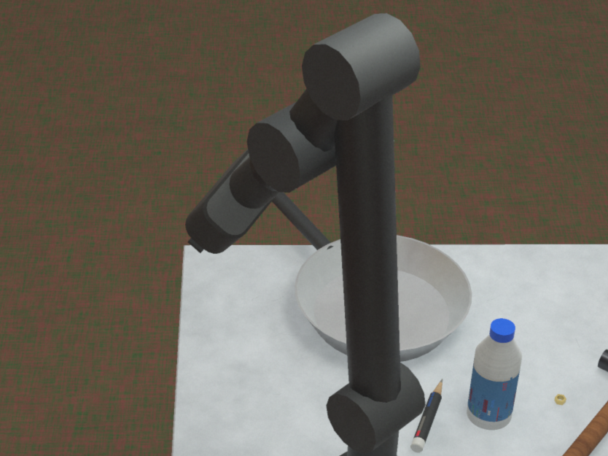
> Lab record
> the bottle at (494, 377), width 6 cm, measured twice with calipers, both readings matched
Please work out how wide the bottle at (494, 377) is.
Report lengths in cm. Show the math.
Actual size: about 6.0 cm, as given
There's nothing to calculate: the width is 6.0 cm.
